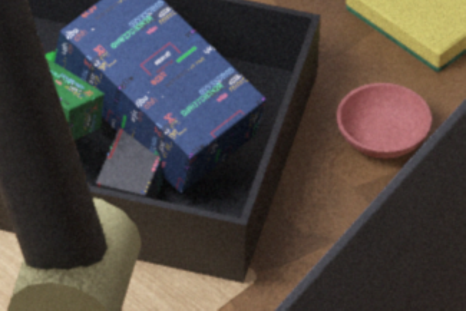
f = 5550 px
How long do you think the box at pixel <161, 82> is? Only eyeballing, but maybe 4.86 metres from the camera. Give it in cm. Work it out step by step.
Depth ≈ 482.5 cm
Endpoints: (86, 12), (231, 153)
Size in the image = sqrt((231 - 86)^2 + (153 - 12)^2) = 202 px
Real size = depth * size in the image / focal length = 482.5 * 202 / 5550 = 17.6 cm
